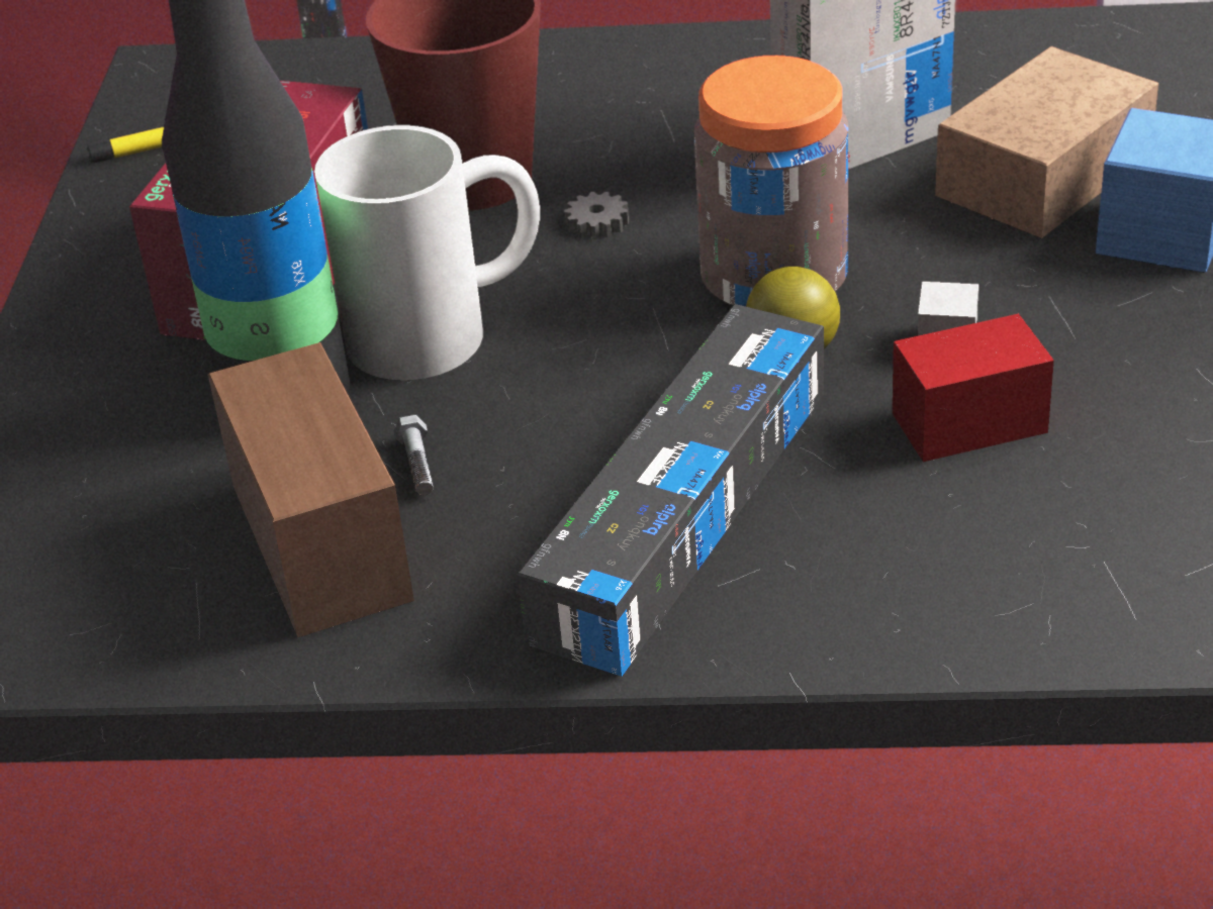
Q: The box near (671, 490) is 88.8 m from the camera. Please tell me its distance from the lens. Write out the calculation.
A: 88.8 m can't be right, so I'll go by the picture.
Physical size ≈ 5.6 cm
Endpoints: (620, 446), (729, 524)
Apparent size = √((729 - 620)² + (524 - 446)²) = 134 px
Focal length ≈ 2160 px
Distance = focal length × physical size / apparent size = 2160 × 5.6 / 134 = 90.3 cm
